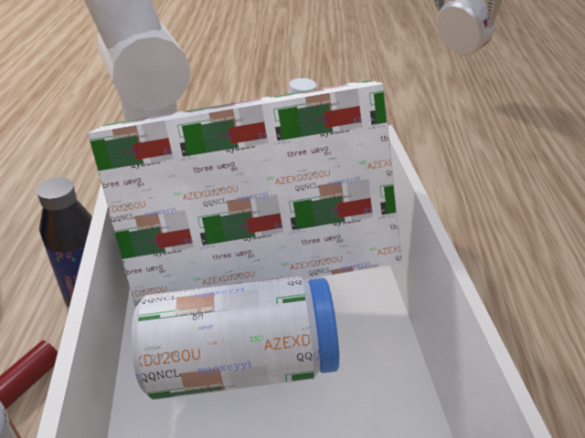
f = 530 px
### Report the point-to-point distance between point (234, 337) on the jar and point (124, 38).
37 cm

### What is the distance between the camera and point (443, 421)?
44.9 cm

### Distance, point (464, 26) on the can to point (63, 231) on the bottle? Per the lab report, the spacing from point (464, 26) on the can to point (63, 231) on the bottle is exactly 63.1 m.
I think there's been a mix-up: it looks like 63.1 cm, not 63.1 m.

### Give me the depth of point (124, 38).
57.5 cm

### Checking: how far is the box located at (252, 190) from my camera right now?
44.7 cm

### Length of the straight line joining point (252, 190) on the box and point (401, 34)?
81.6 cm

